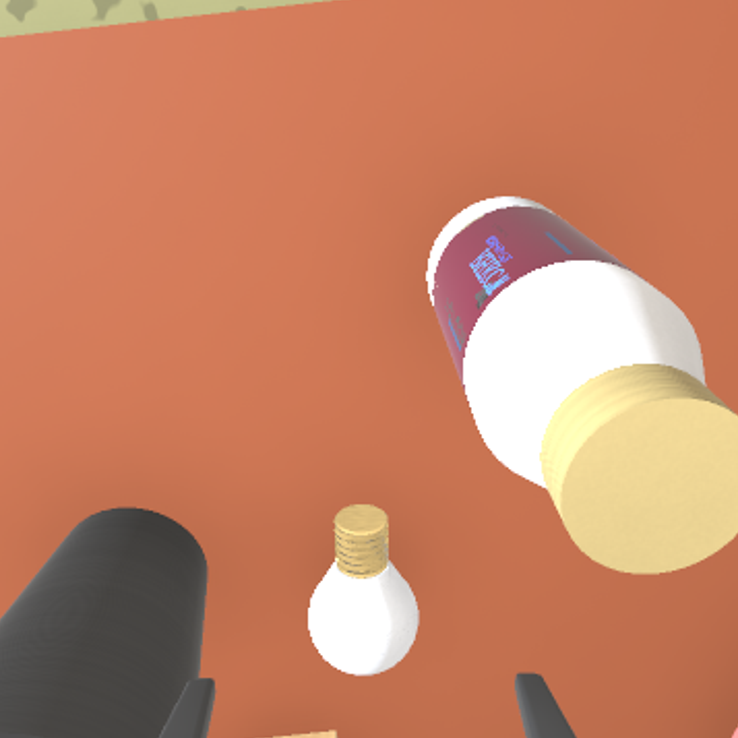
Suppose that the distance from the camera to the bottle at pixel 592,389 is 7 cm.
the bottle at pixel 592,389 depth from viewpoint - 7 cm.
